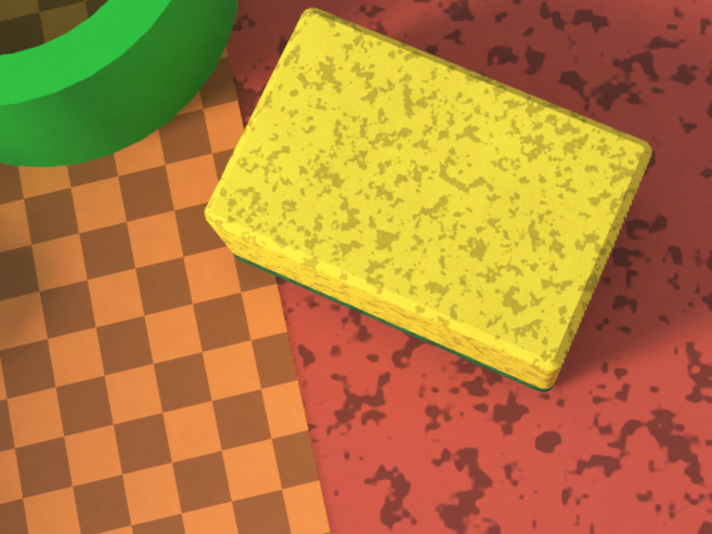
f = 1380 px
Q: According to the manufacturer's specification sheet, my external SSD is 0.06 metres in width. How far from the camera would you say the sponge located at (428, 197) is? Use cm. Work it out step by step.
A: True span ≈ 8.7 cm
Edge pixels: (249, 119), (602, 270)
Span in pixels = √((602 - 249)² + (270 - 119)²) = 384 px
Distance from the camera = focal length × true span / span in pixels = 1380 × 8.7 / 384 = 31.3 cm
